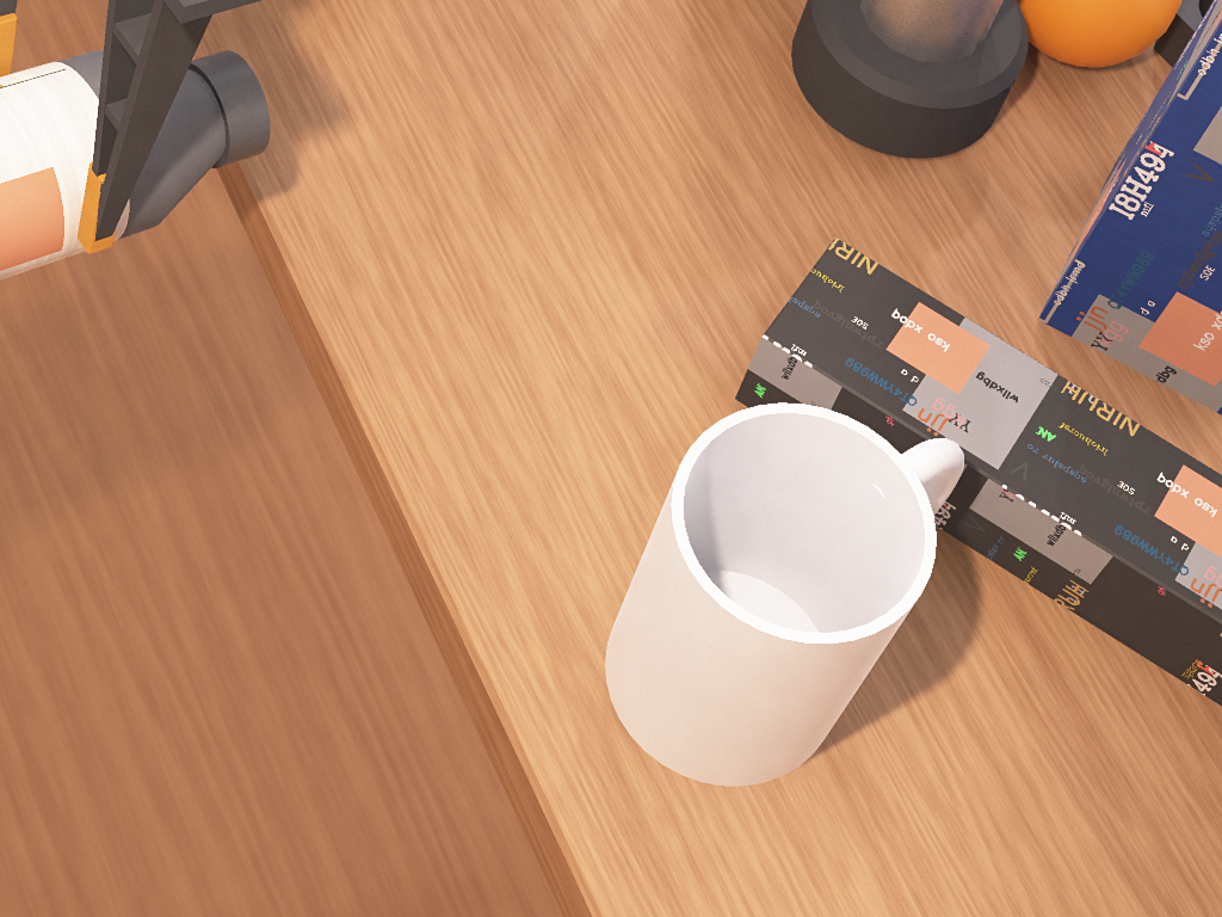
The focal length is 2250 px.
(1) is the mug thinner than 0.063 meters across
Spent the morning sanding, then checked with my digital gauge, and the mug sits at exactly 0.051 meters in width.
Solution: Yep
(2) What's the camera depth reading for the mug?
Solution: ~0.493 meters
